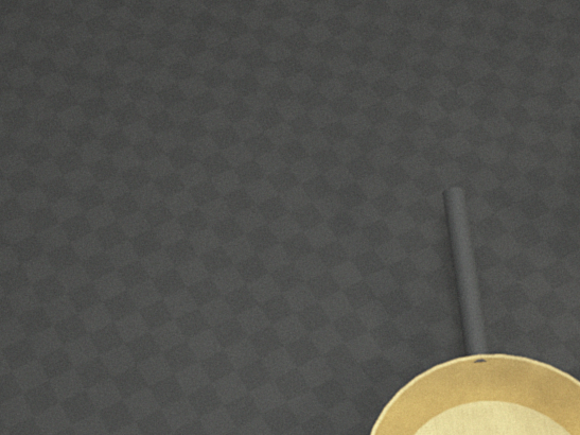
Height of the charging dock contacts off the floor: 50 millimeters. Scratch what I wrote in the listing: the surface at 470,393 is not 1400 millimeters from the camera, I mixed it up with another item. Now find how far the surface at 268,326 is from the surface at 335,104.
About 274 millimeters
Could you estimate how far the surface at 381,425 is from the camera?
About 1131 millimeters
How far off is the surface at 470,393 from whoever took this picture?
About 1177 millimeters
